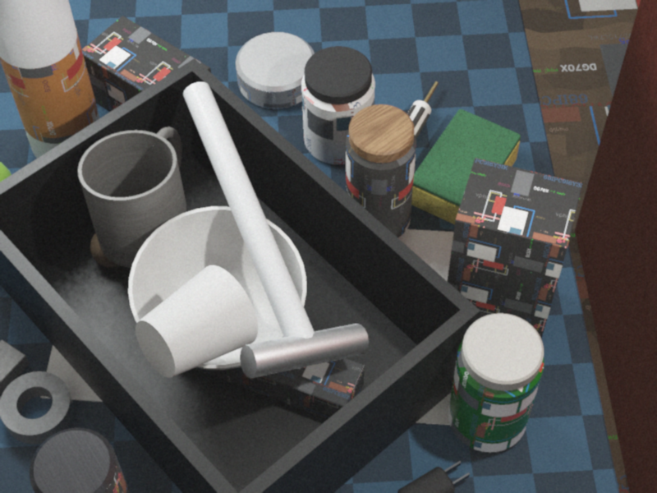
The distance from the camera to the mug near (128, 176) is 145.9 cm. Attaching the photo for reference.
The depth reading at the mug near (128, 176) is 145.9 cm.
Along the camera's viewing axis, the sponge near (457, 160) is 153.1 cm out.
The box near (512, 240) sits 126.4 cm from the camera.
